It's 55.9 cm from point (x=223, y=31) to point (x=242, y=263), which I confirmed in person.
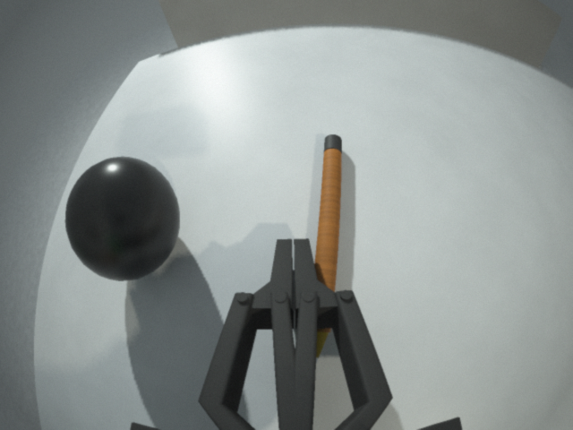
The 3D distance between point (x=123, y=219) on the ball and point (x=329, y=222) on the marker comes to 10.8 cm.
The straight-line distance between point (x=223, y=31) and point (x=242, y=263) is 55.9 cm.
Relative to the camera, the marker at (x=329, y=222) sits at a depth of 13.4 cm.
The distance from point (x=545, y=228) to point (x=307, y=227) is 21.4 cm.
